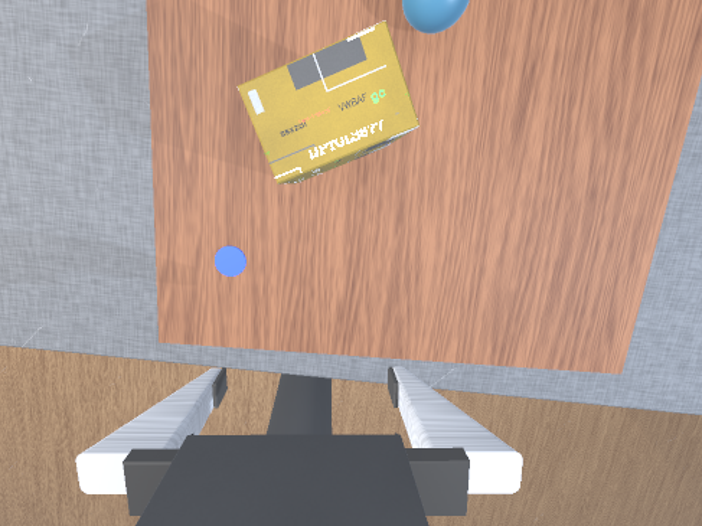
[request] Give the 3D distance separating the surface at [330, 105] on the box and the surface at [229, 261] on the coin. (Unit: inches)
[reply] 6 inches.
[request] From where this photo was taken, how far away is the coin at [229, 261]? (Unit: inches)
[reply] 9.8 inches.
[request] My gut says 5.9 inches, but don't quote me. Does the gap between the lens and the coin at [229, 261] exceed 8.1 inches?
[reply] Yes.
